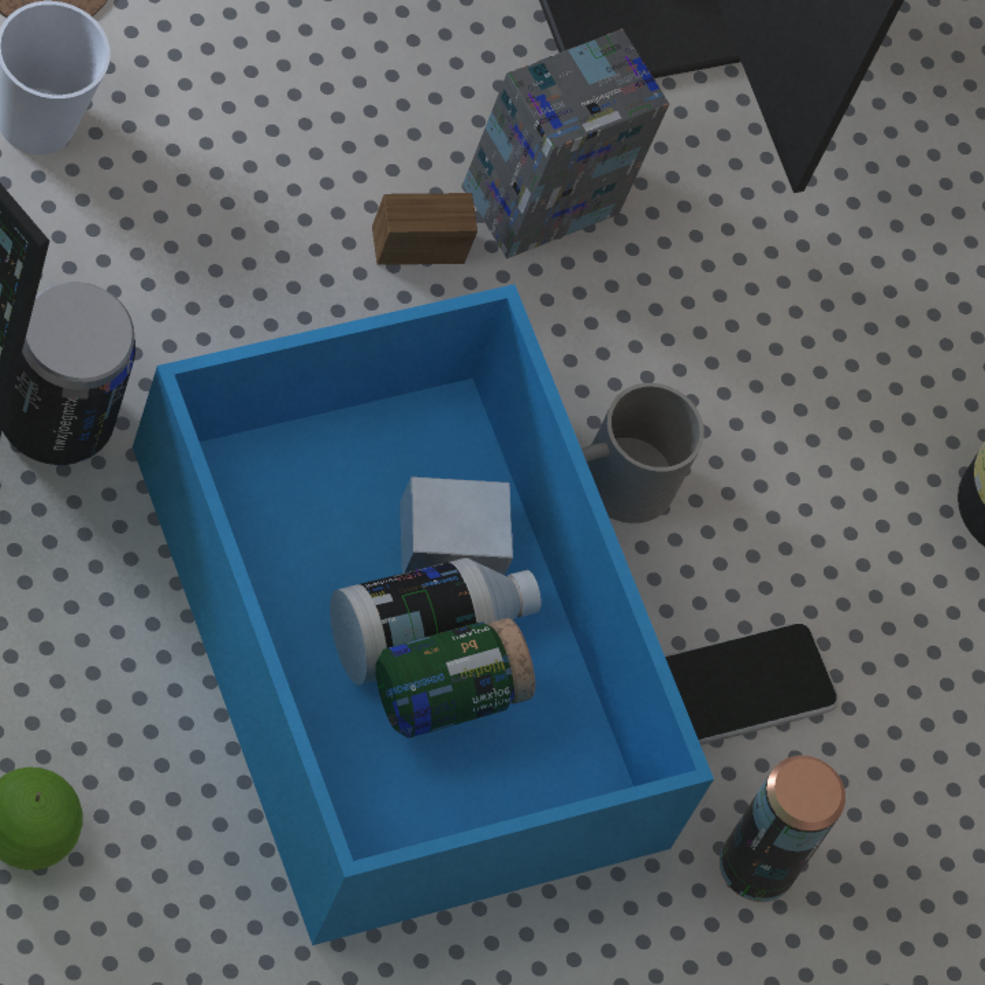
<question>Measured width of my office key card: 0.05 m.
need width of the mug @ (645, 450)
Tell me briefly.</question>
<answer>It's about 0.07 m across.</answer>
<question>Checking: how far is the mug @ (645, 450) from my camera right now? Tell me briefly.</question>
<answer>Maybe 3.34 m.</answer>
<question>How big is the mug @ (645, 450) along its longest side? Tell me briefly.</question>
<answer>Probably 0.09 m.</answer>
